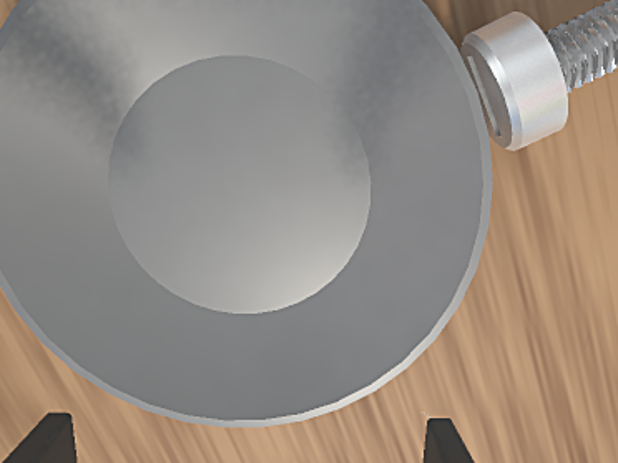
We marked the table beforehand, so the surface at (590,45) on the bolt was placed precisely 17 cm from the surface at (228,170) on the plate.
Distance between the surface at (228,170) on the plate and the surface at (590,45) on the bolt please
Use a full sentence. The 3D distance between the surface at (228,170) on the plate and the surface at (590,45) on the bolt comes to 17 cm.
